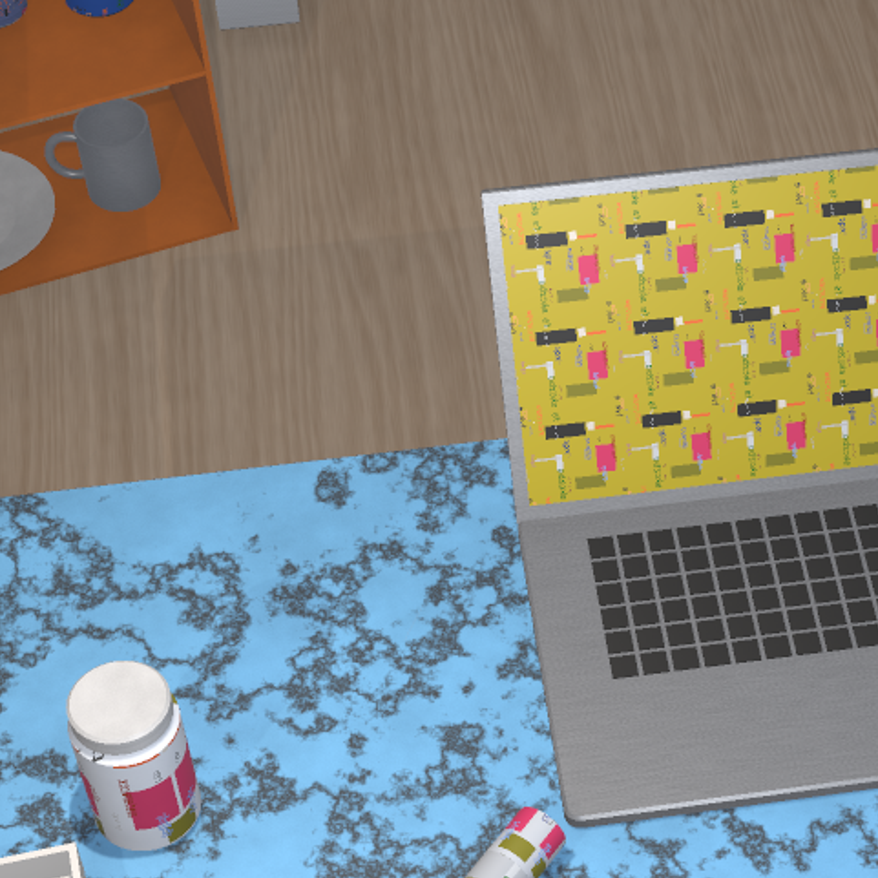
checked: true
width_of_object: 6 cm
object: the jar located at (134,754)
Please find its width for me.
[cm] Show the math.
Physical size = 6.0 cm (as stated)
There's nothing to calculate: the width is 6.0 cm.
